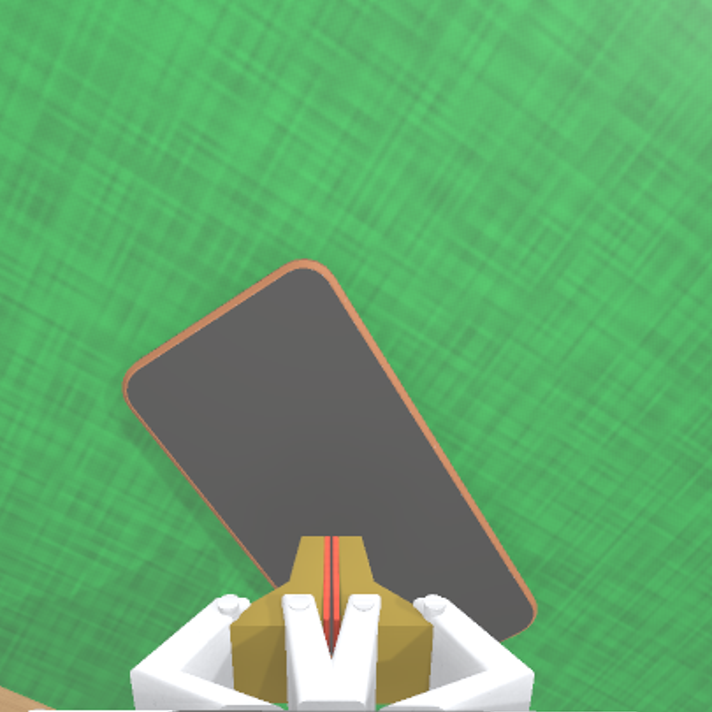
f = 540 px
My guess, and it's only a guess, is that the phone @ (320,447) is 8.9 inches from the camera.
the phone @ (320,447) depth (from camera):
6.5 inches.
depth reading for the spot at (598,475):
7.2 inches.
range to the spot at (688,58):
6 inches.
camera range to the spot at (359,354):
6.2 inches.
